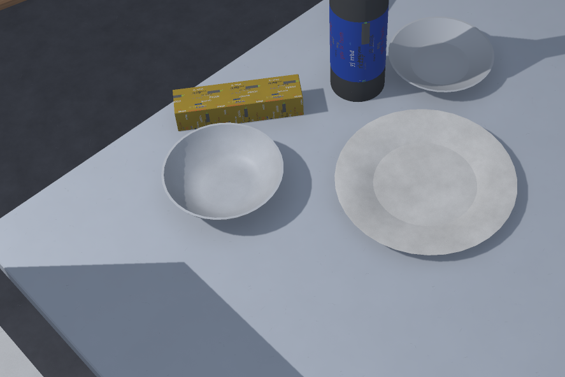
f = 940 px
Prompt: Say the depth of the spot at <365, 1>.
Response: 1145 millimetres

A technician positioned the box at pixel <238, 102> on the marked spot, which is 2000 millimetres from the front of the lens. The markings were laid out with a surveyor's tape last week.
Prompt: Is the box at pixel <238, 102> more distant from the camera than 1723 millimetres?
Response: yes

